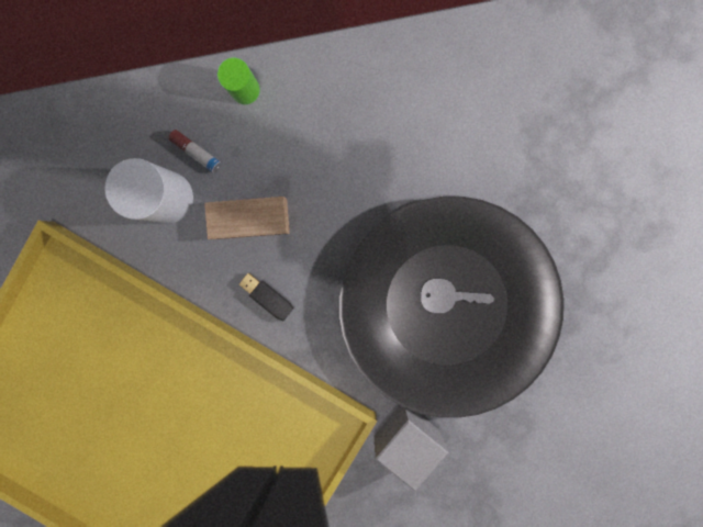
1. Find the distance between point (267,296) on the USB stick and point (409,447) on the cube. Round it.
16 centimeters
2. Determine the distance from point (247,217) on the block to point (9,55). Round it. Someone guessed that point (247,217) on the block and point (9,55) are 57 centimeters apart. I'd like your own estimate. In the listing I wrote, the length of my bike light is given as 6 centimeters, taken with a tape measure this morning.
124 centimeters
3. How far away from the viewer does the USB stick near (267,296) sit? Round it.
32 centimeters
